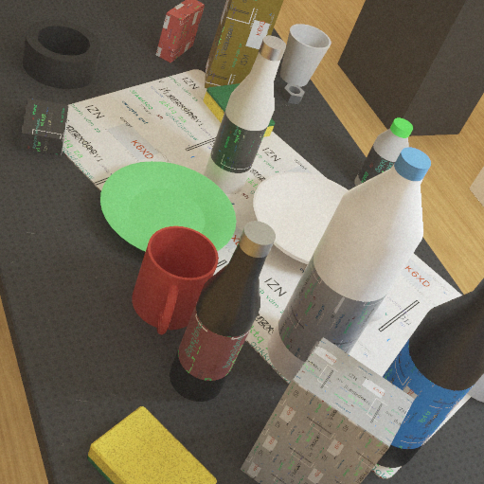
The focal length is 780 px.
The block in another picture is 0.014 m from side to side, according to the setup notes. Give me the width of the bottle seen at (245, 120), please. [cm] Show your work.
Distance ≈ 100.9 cm
Opposite edges: (227, 106), (268, 122)
Size in pixels = √((268 - 227)² + (122 - 106)²) = 44 px
Actual size = distance × size in pixels / focal length = 100.9 × 44 / 780 = 5.7 cm
